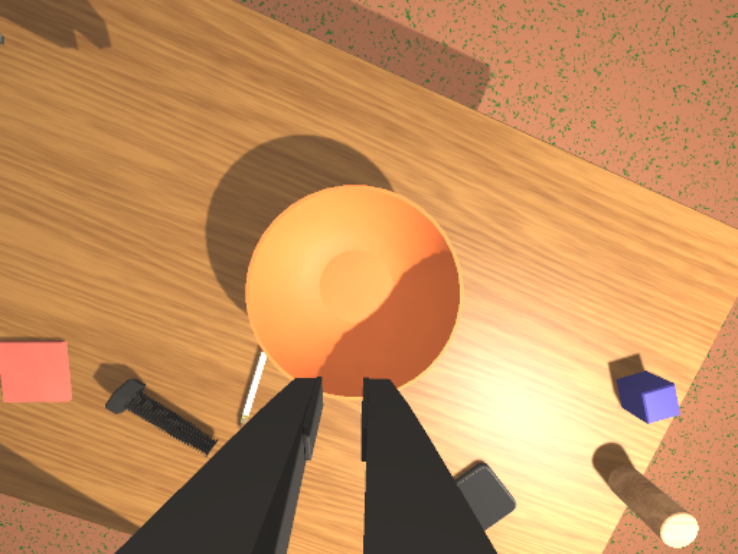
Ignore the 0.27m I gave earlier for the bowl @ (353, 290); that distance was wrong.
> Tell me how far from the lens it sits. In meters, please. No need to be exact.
0.33m
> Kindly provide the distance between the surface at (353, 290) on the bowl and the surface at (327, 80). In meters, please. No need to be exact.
0.21m
